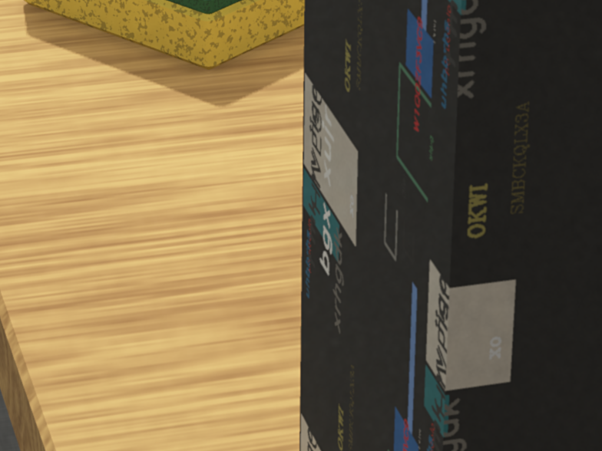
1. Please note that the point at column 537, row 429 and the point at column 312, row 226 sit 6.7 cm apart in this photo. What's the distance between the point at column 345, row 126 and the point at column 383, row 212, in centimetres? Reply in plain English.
The straight-line distance between the point at column 345, row 126 and the point at column 383, row 212 is 2 cm.
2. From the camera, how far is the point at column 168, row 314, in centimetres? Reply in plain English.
Relative to the camera, the point at column 168, row 314 sits at a depth of 51.7 cm.
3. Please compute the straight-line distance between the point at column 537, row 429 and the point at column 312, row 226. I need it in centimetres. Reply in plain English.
The point at column 537, row 429 and the point at column 312, row 226 are 6.7 cm apart.
